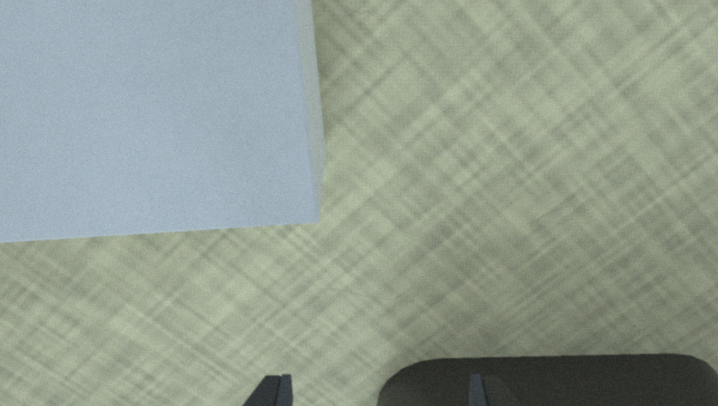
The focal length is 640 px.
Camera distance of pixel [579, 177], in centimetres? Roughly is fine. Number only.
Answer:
21
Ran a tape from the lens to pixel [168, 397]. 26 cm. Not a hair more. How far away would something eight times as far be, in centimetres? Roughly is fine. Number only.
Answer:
208
